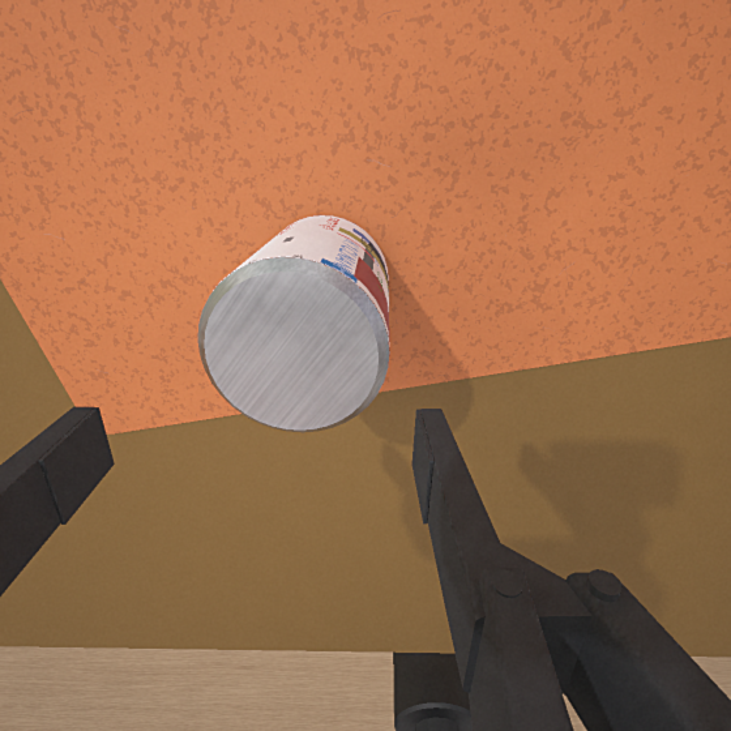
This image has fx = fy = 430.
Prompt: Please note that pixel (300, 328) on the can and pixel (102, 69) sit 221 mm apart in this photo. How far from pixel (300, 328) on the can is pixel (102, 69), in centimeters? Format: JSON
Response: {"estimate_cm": 22.1}

